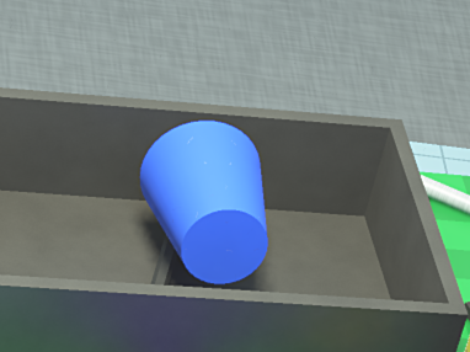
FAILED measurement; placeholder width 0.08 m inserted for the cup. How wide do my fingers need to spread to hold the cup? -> about 0.07 m
